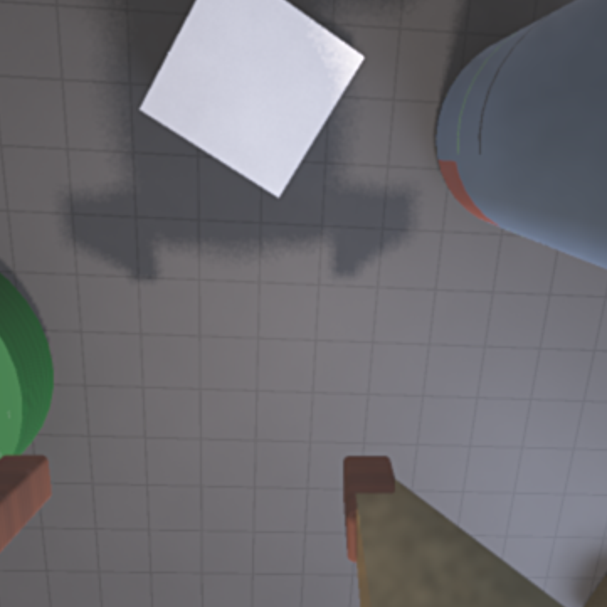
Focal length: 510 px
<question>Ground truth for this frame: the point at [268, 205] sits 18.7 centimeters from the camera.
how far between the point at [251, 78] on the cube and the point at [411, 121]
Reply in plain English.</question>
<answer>Measured in 3D, the distance from the point at [251, 78] on the cube to the point at [411, 121] is 6.9 centimeters.</answer>
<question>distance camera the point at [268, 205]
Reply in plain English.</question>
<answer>The depth at the point at [268, 205] is 18.7 centimeters.</answer>
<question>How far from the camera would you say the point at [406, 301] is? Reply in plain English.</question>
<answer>The z-distance from the camera to the point at [406, 301] is 19.8 centimeters.</answer>
